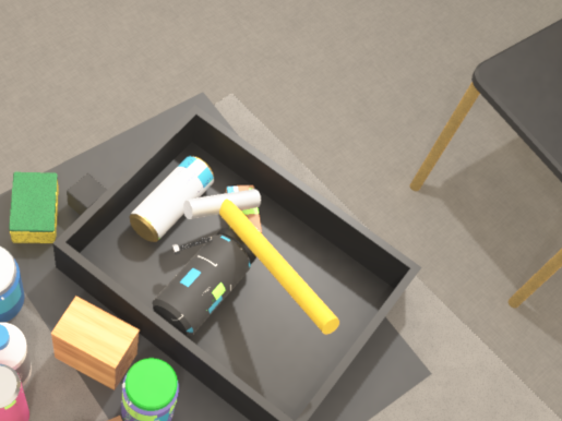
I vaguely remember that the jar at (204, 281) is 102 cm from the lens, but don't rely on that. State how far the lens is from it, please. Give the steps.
Real span ≈ 14.9 cm
Edges: (168, 322), (240, 240)
Apparent span = √((240 - 168)² + (322 - 240)²) = 109 px
Focal length ≈ 870 px
Depth = focal length × real span / apparent span = 870 × 14.9 / 109 = 118.9 cm
